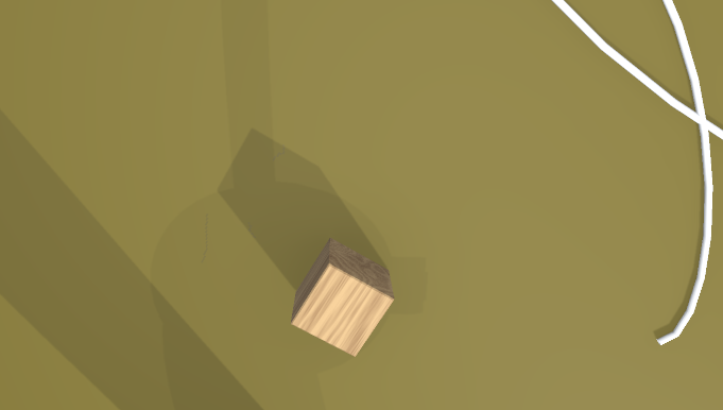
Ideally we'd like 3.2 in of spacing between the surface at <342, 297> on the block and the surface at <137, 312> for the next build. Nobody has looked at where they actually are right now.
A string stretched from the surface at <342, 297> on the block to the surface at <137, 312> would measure 4.1 in.
